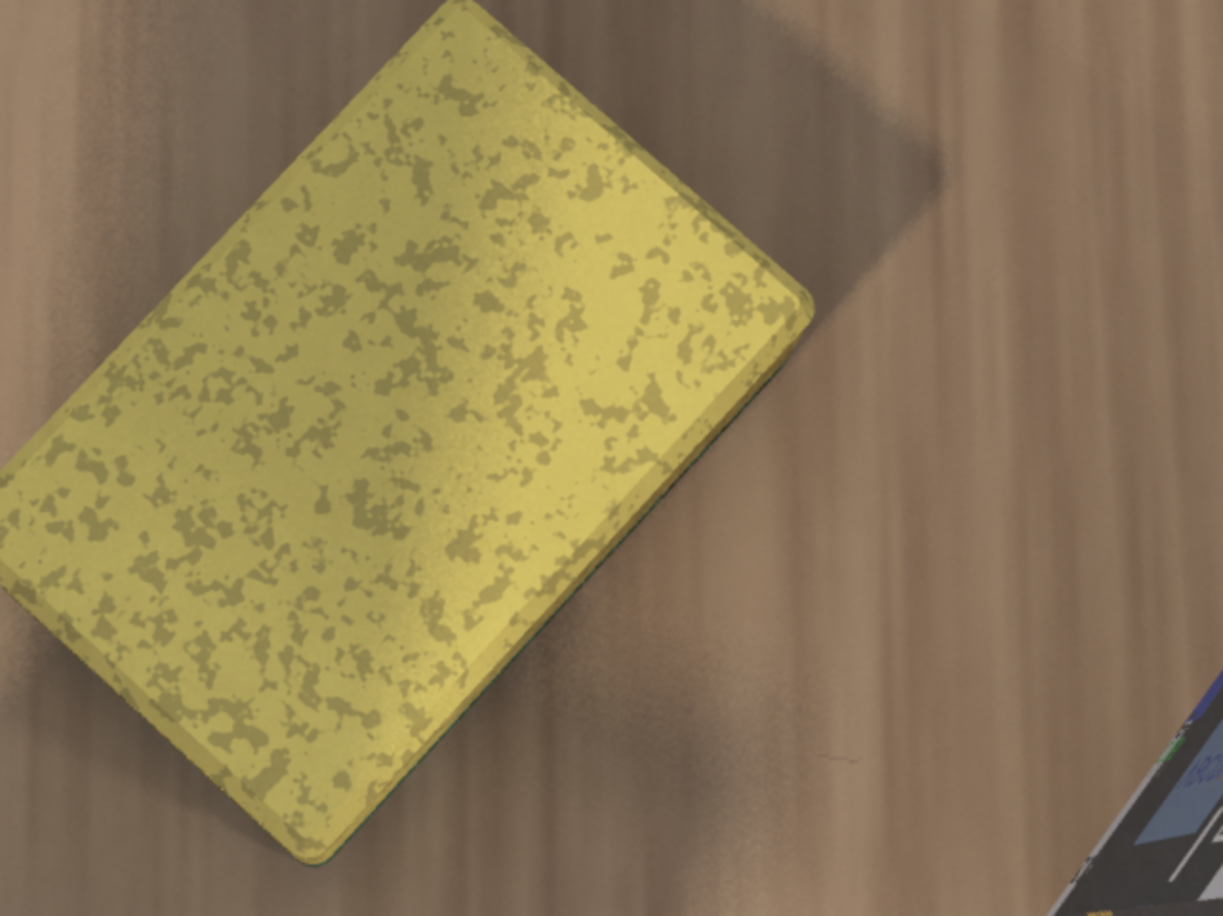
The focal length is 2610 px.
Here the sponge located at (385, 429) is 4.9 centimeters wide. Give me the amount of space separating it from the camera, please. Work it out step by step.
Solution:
Real size = 4.9 cm (your figure)
Endpoints: (205, 256), (572, 594)
Apparent size = √((572 - 205)² + (594 - 256)²) = 499 px
Depth = focal length × real size / apparent size = 2610 × 4.9 / 499 = 25.6 cm
